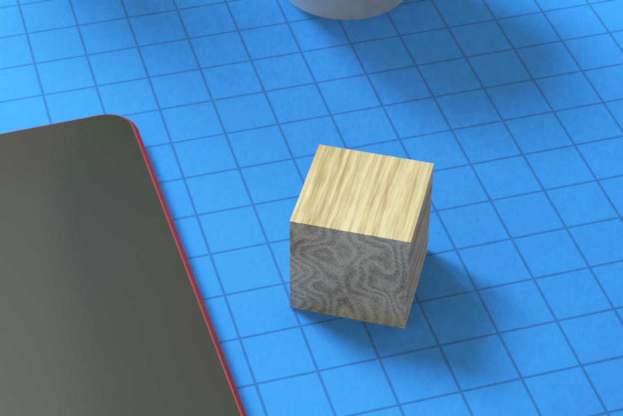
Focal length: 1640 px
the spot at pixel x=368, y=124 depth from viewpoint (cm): 55
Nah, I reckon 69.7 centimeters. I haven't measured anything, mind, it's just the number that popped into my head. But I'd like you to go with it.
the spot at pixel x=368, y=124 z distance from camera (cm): 55
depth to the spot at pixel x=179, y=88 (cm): 56.4
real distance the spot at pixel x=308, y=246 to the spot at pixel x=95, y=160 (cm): 9.2
